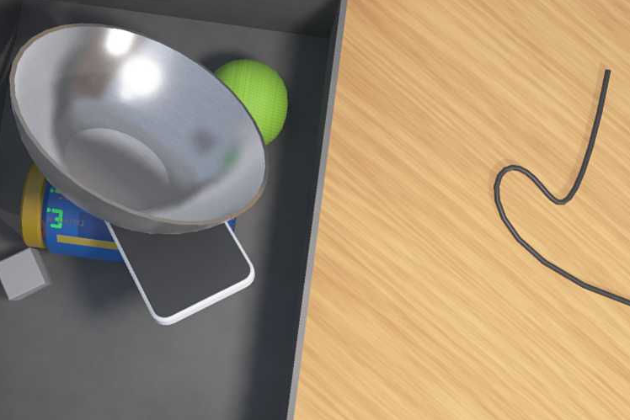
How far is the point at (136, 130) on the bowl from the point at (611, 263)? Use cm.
39.1 centimetres
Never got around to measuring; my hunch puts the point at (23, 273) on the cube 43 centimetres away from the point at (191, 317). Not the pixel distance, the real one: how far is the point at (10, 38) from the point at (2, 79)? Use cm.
3.4 centimetres
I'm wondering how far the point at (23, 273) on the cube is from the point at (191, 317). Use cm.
13.2 centimetres
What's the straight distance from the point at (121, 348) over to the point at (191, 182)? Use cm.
16.1 centimetres
